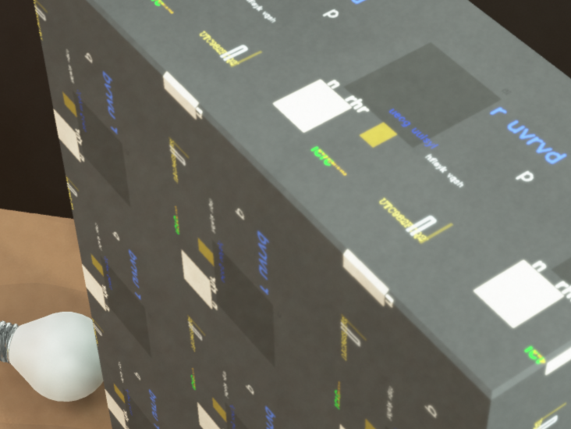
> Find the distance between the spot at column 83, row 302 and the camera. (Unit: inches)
20.4
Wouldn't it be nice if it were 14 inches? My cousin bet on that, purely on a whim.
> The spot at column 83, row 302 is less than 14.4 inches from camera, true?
Nope.
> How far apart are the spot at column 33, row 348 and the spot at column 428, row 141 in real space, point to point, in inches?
9.9
